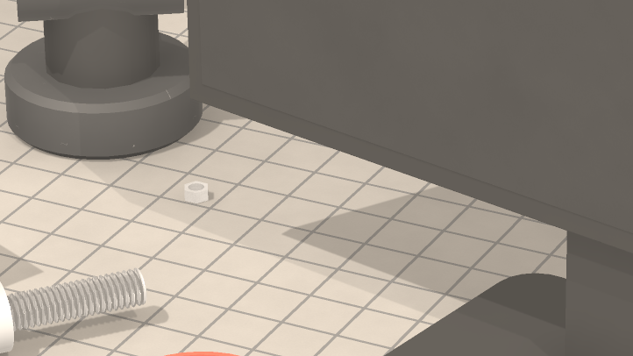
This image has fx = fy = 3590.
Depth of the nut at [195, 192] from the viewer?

198 centimetres

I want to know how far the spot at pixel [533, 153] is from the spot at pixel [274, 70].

16 centimetres

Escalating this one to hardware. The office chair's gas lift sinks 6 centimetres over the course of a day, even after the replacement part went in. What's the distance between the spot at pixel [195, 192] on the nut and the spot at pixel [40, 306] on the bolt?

17 centimetres

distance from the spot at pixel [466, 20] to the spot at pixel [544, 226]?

24 centimetres

